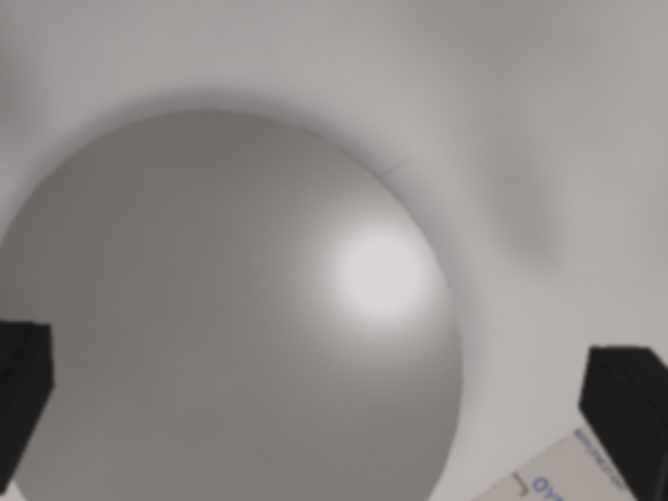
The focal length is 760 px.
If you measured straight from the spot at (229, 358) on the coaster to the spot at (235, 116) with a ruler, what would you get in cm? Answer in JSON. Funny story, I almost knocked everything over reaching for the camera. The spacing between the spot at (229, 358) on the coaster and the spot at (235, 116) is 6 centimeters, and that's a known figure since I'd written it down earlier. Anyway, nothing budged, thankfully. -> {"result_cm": 6}
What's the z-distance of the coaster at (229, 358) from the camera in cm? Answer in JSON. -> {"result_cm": 19.1}
